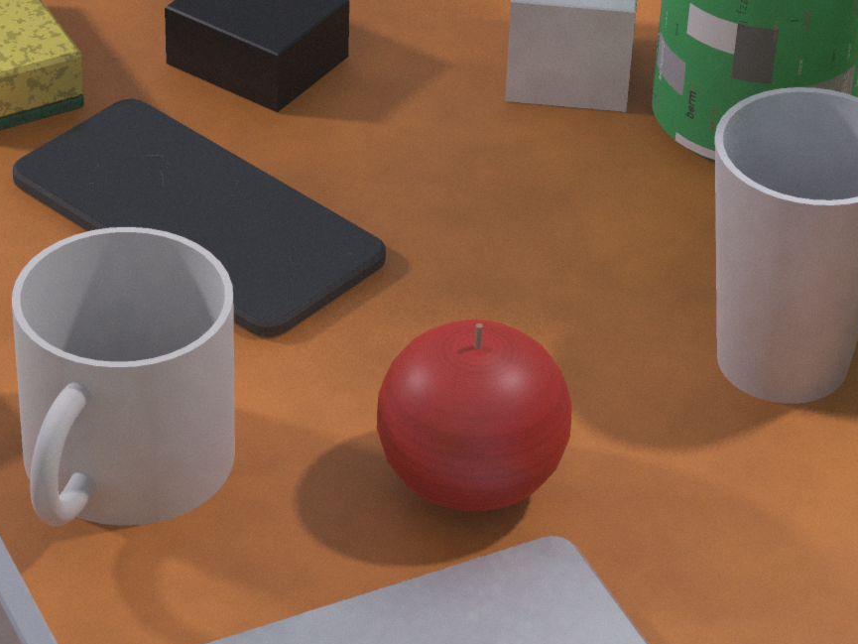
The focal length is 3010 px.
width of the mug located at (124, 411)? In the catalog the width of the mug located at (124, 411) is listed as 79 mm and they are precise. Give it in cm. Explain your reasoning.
True span ≈ 7.9 cm (as stated)
No estimate is needed, so the answer is 7.9 cm.
